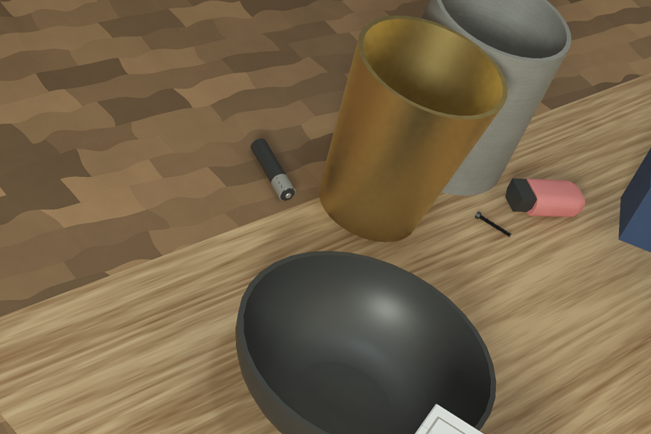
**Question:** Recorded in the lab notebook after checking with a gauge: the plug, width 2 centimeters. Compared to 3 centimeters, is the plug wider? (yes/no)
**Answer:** No

